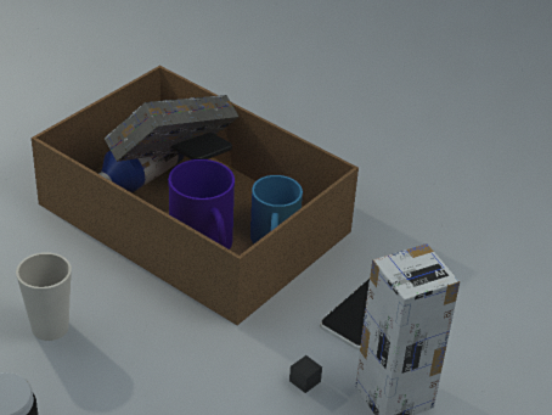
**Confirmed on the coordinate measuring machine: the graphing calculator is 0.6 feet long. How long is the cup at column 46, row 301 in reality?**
0.4 feet

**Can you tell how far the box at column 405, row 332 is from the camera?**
4.4 feet

